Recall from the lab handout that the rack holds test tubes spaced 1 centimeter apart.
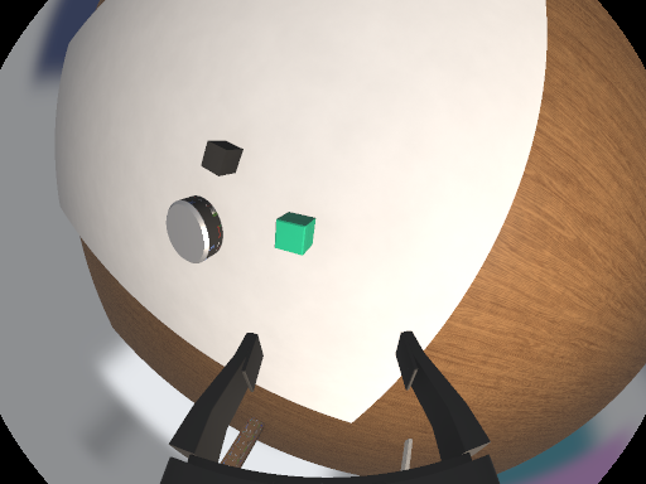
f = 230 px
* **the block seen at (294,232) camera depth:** 20.5 centimeters
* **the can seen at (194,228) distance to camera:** 23.8 centimeters
